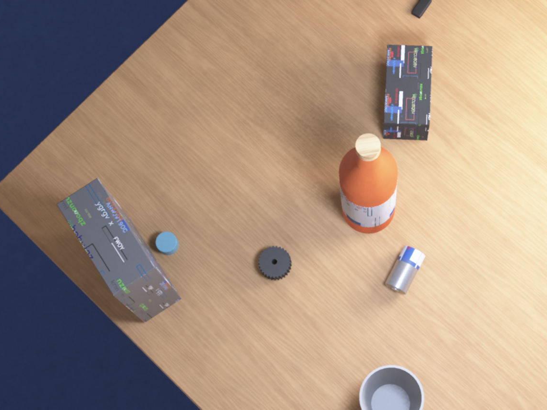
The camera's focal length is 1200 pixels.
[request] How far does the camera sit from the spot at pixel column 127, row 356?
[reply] Around 2.48 m.
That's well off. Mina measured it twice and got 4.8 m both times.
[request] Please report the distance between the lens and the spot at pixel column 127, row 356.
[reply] 4.8 m.
